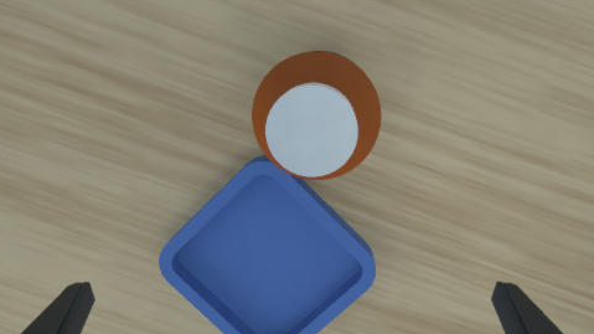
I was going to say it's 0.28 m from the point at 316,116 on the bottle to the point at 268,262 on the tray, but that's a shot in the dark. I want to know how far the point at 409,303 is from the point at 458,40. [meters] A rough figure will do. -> 0.15
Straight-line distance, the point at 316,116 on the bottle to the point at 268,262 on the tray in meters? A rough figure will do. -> 0.16
